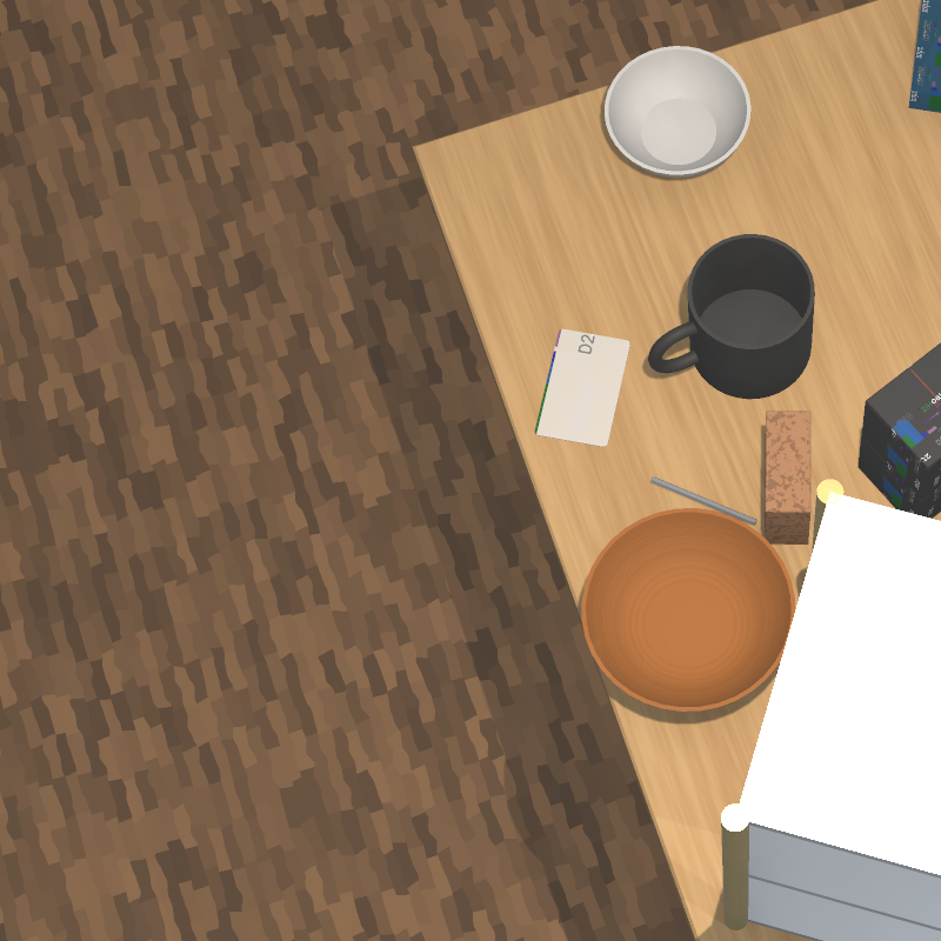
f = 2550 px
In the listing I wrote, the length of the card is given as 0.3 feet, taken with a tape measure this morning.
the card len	0.3 feet
